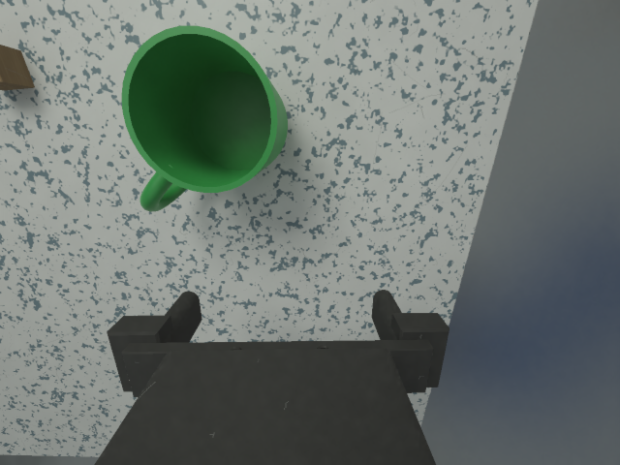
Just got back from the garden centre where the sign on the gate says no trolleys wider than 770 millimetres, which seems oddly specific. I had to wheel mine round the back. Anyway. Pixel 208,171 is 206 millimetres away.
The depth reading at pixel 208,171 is 206 millimetres.
